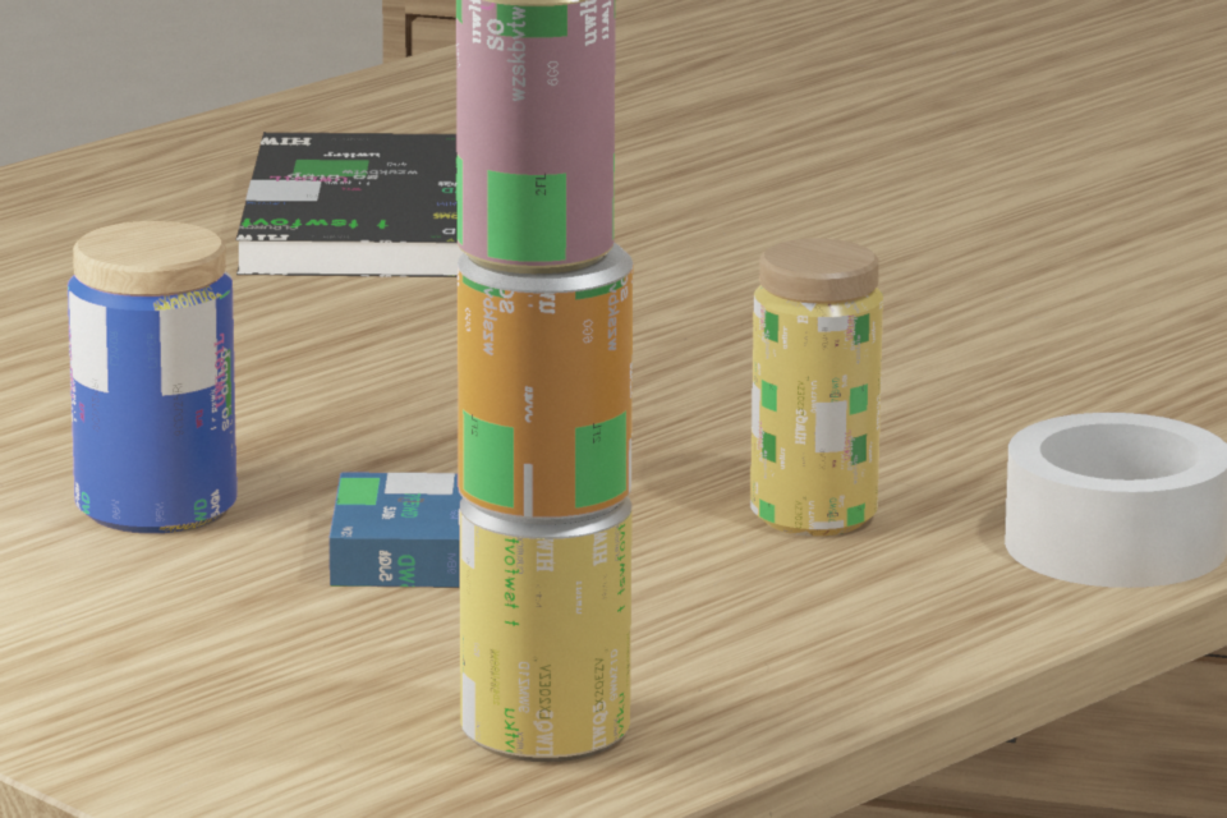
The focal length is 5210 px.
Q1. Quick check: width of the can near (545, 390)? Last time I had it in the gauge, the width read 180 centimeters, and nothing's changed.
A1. About 7 centimeters, going by the photo. Is 180 centimeters a typo?

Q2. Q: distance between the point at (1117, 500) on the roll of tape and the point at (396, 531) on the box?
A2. approximately 34 centimeters

